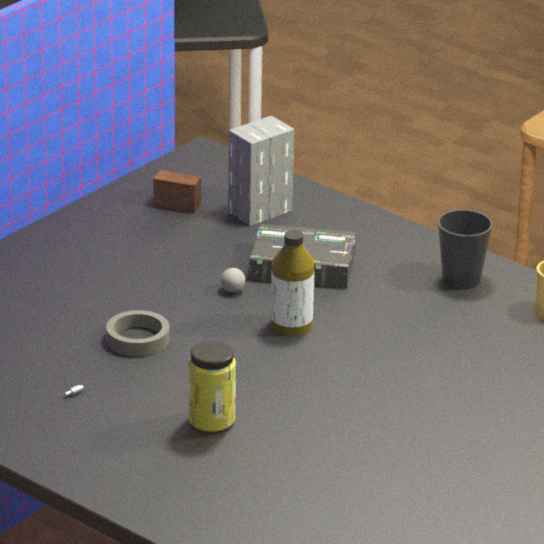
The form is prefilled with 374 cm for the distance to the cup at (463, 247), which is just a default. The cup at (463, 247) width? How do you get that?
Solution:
Distance ~ 422.6 cm
Opposite edges: (440, 249), (487, 249)
Size in pixels = 487 - 440 = 47 px
Focal length ~ 2590 px
Real size = distance * size in pixels / focal length = 422.6 * 47 / 2590 = 7.7 cm
